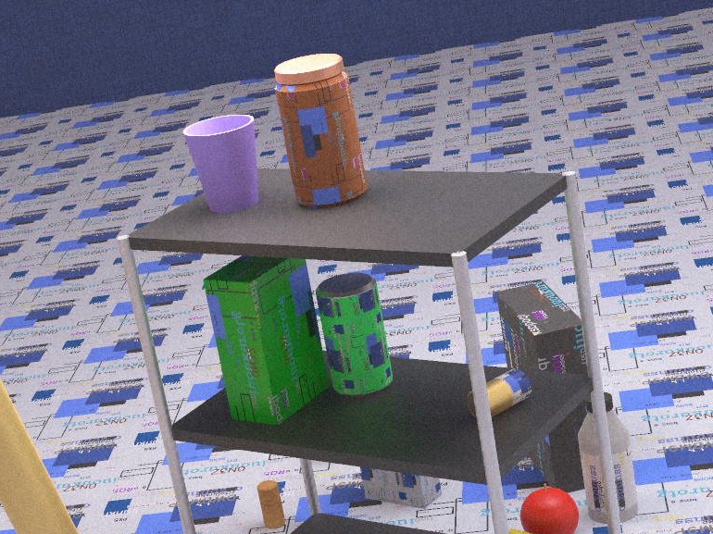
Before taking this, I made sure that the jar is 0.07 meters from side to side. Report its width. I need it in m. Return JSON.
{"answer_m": 0.07}

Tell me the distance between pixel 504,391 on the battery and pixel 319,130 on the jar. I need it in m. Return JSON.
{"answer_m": 0.31}

